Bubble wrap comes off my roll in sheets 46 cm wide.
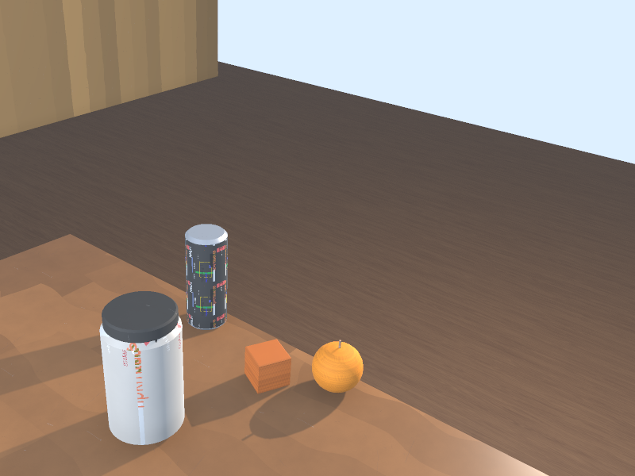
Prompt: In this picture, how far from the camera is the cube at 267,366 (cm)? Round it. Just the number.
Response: 73

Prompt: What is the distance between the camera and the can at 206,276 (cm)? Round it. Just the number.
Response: 81

